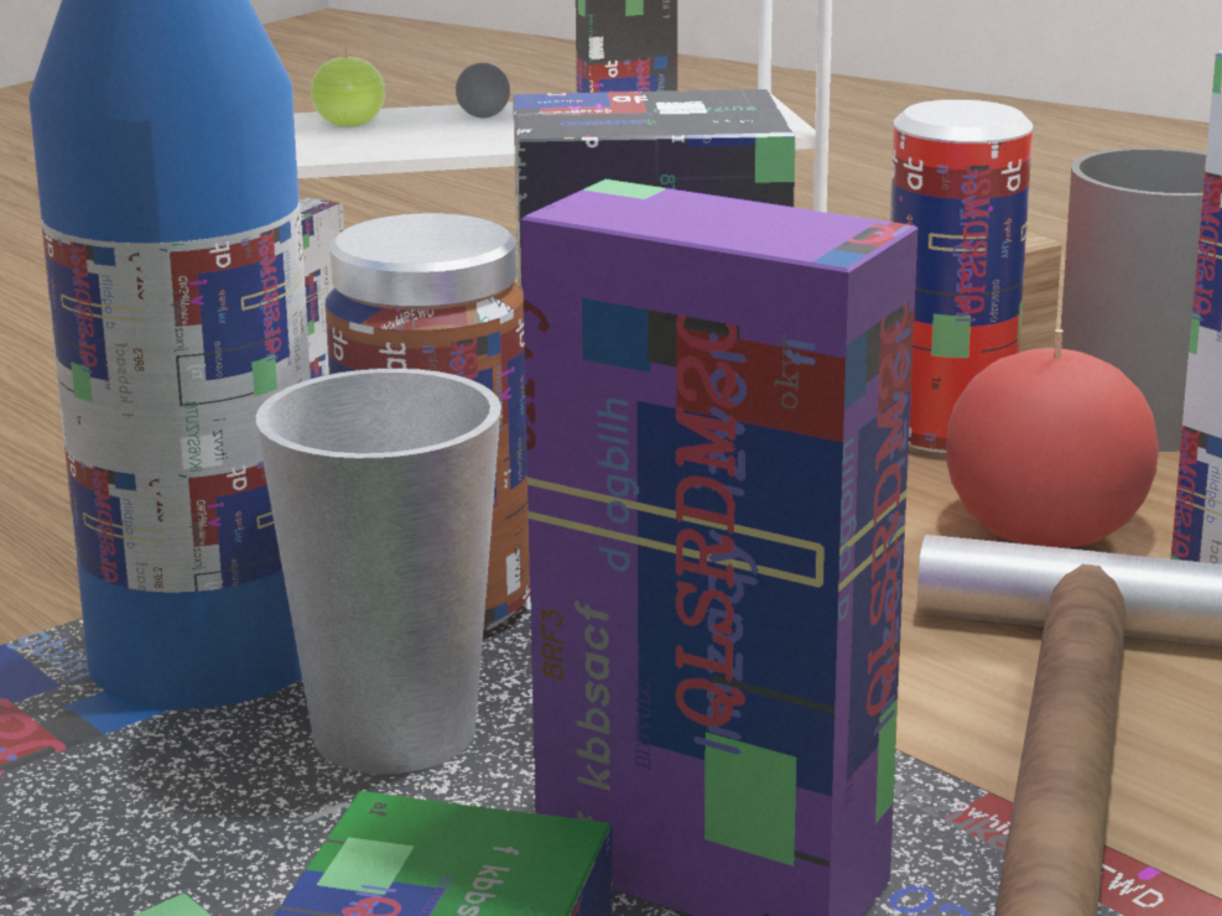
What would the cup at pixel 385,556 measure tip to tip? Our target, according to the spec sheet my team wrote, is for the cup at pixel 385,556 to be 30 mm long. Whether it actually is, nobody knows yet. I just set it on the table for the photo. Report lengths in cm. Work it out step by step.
Depth ~ 63.3 cm
Edges: (378, 369), (378, 773)
Apparent span = 773 - 369 = 404 px
Focal length ~ 2140 px
Physical span = depth * apparent span / focal length = 63.3 * 404 / 2140 = 12.0 cm
